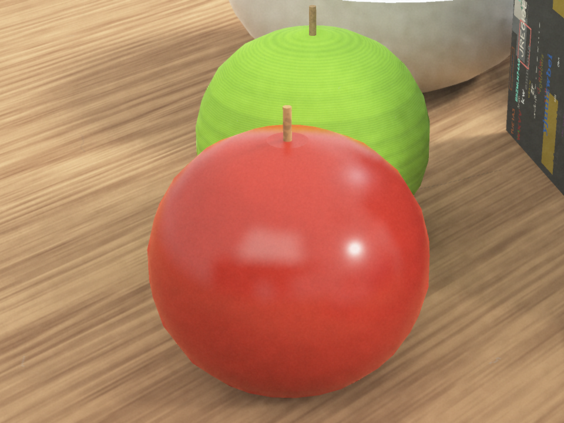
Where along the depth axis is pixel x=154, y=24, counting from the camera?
I'd estimate 739 millimetres.
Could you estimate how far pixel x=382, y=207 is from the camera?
Estimated at 388 millimetres.
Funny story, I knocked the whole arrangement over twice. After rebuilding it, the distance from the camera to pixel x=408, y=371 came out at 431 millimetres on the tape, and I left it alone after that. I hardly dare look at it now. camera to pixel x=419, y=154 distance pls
Depth: 480 millimetres.
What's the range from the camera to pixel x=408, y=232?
That's 392 millimetres.
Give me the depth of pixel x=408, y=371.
It's 431 millimetres, as stated.
